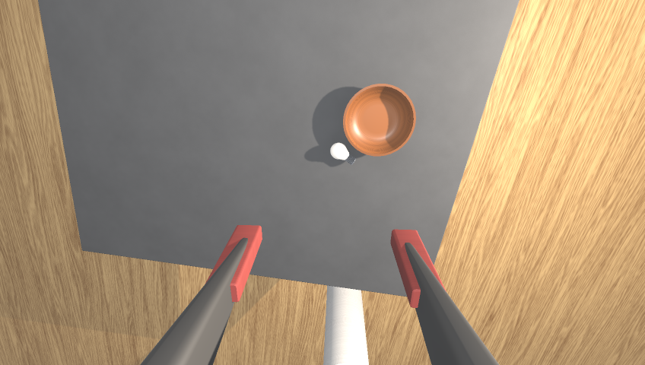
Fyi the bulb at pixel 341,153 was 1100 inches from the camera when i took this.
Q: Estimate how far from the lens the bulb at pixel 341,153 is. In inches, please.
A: I think there's been a mix-up: it looks like 16.3 inches, not 1100 inches.
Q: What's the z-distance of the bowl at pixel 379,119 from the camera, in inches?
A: ~16.3 inches
